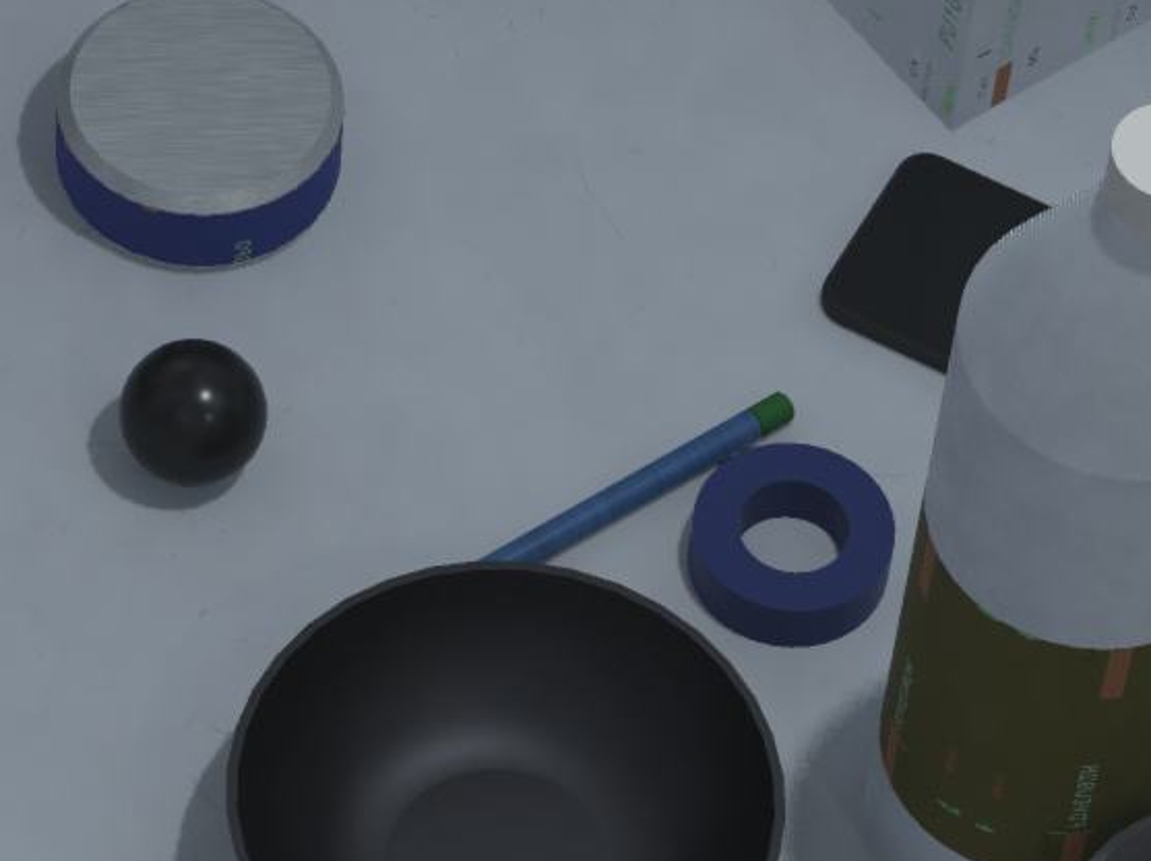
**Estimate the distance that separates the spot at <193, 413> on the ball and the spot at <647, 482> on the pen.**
roughly 0.14 m

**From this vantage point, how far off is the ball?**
Depth: 1.84 m.

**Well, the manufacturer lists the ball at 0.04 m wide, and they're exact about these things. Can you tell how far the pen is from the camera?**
The depth is 1.8 m.

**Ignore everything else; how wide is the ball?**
It's 0.04 m, as stated.

